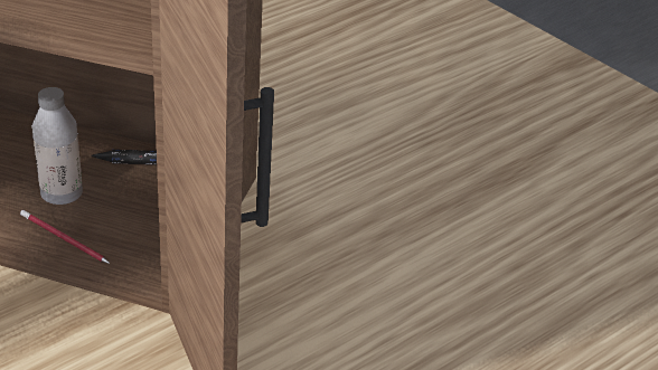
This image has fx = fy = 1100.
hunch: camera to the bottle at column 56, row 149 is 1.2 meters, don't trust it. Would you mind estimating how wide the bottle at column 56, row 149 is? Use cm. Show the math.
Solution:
Depth ≈ 130.4 cm
Opposite edges: (35, 147), (77, 143)
Size in pixels = √((77 - 35)² + (147 - 143)²) = 42 px
Physical size = depth × size in pixels / focal length = 130.4 × 42 / 1100 = 5.0 cm
